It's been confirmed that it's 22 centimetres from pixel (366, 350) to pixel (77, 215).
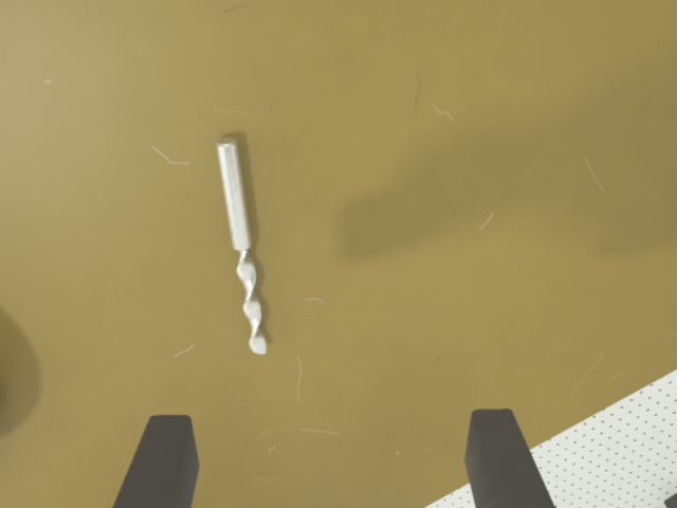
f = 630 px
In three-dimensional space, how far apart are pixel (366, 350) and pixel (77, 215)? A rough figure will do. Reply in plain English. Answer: Using the given value, 22 centimetres.
